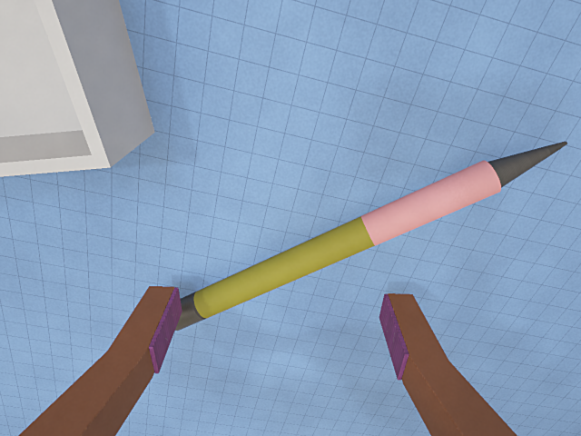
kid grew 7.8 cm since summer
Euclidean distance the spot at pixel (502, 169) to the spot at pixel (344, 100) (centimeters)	5.1
